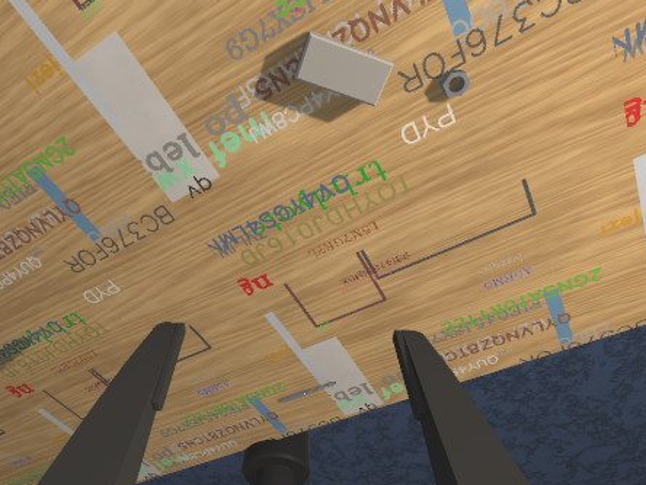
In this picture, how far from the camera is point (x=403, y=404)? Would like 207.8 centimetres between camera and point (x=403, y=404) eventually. 150.2 centimetres
